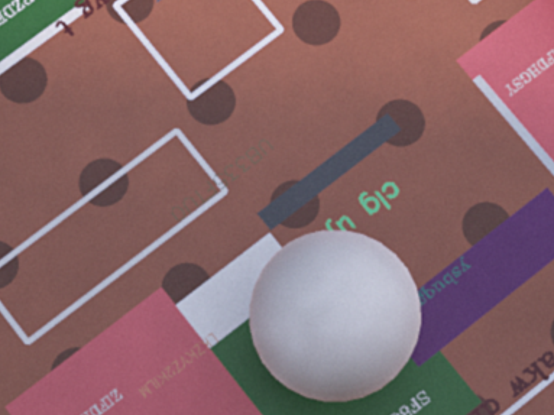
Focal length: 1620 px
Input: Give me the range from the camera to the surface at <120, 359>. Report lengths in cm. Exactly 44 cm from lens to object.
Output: 44 cm
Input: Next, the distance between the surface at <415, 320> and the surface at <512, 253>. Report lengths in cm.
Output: 4.9 cm
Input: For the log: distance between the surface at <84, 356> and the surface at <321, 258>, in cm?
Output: 7.8 cm
